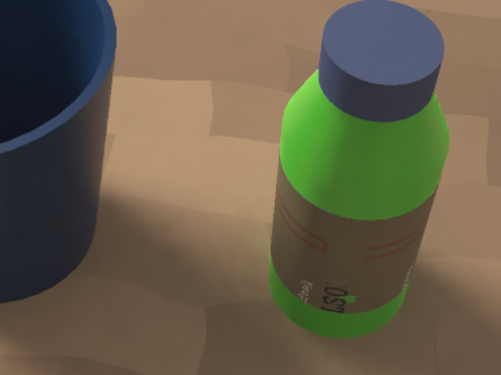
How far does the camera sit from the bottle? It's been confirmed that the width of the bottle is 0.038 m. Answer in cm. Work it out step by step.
True size ≈ 3.8 cm (from the question)
Edges: (280, 146), (436, 190)
Size in the image = √((436 − 280)² + (190 − 146)²) = 162 px
Focal length ≈ 990 px
Depth = focal length × true size / size in the image = 990 × 3.8 / 162 = 23.2 cm
